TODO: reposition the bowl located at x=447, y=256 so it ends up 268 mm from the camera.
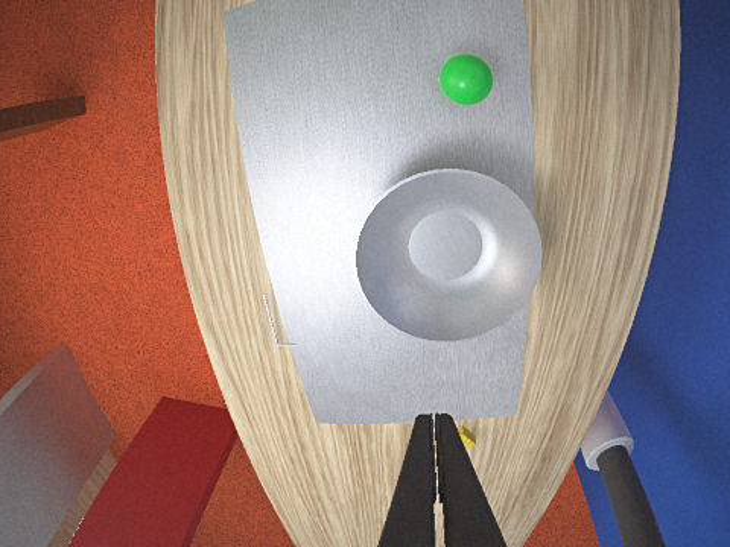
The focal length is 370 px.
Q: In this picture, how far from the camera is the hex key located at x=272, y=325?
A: 440 mm
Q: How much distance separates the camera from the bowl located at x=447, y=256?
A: 369 mm
